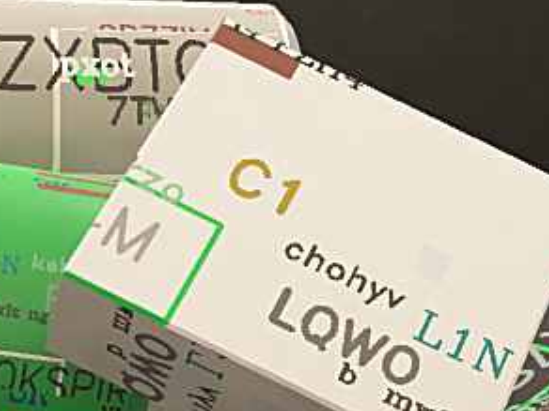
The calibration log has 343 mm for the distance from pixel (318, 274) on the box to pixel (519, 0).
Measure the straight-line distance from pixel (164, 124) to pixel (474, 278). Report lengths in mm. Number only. 67
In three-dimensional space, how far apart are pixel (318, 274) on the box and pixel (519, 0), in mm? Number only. 343
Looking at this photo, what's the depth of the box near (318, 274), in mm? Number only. 347
